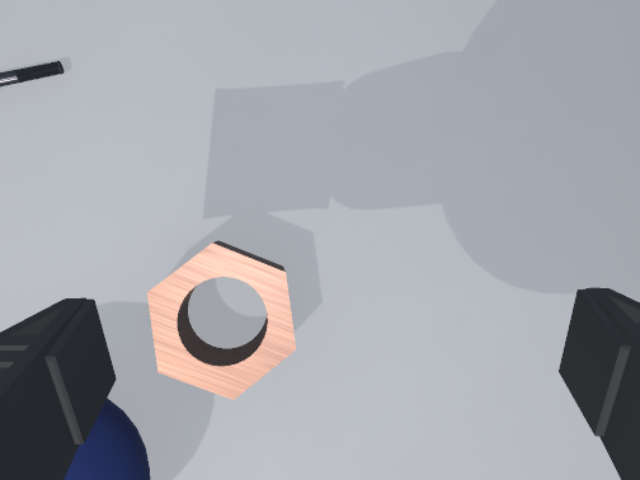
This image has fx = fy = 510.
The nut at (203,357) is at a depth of 15cm.
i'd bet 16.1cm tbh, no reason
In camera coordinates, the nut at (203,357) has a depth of 15cm.
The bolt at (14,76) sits 15.1cm from the camera.
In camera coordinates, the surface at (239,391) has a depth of 14.6cm.
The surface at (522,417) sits 17.7cm from the camera.
